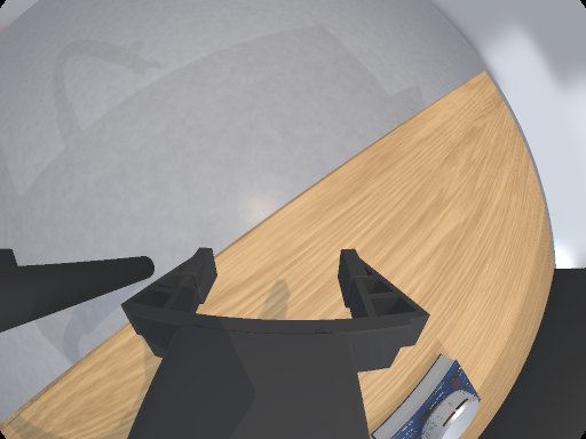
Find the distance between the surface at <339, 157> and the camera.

1.014 metres.

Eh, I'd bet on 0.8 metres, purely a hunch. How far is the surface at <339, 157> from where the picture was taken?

1.014 metres.

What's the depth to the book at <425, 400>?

0.165 metres.

